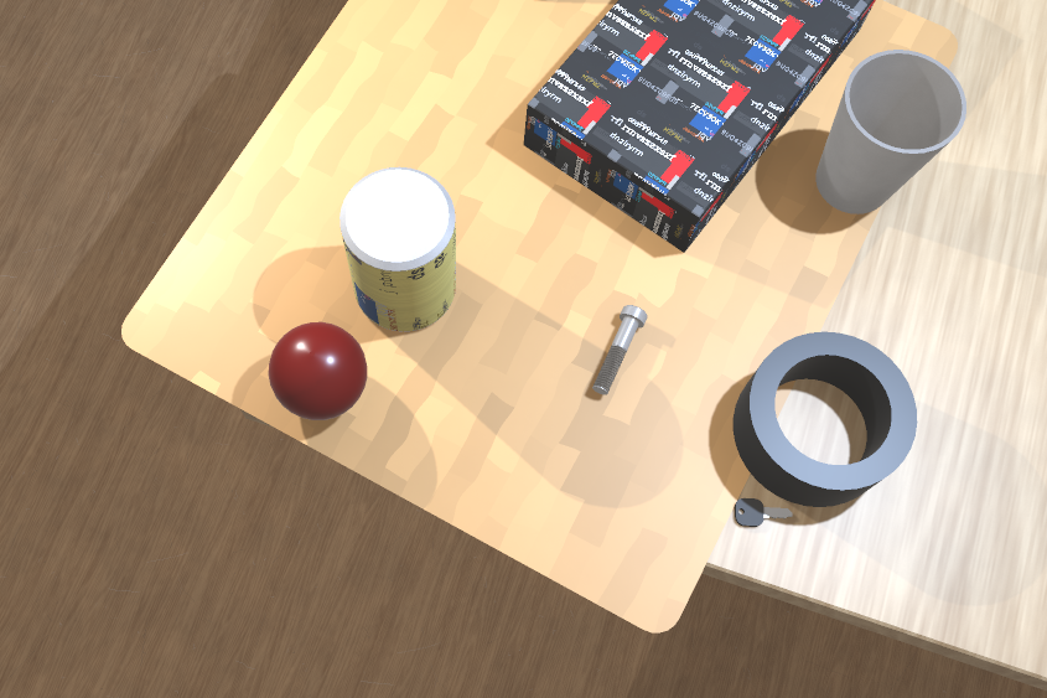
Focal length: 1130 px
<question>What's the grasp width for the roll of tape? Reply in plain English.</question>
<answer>roughly 118 millimeters</answer>
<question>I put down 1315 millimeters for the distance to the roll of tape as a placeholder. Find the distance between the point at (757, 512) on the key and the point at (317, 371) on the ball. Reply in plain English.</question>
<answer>310 millimeters or so.</answer>
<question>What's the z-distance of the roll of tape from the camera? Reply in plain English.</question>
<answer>770 millimeters.</answer>
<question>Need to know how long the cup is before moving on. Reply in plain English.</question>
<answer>118 millimeters or so.</answer>
